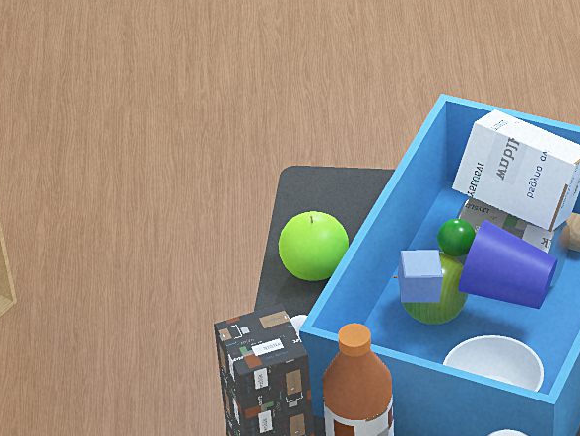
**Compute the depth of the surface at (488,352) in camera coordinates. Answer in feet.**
Somewhere near 7.2 feet.

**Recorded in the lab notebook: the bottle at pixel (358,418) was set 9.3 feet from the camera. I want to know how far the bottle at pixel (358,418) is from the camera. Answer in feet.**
9.3 feet, as you mentioned.

